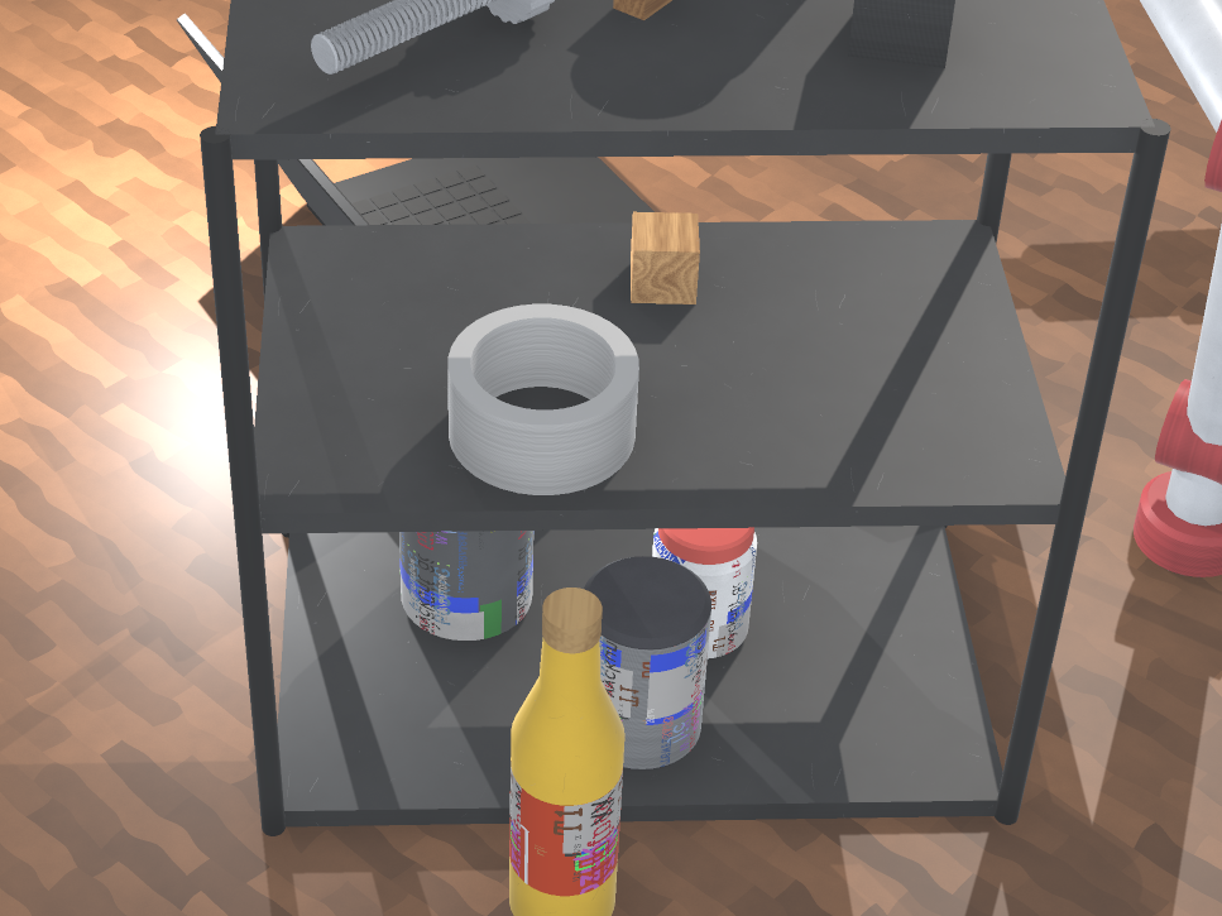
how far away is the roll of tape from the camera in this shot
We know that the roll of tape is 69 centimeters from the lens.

69 centimeters

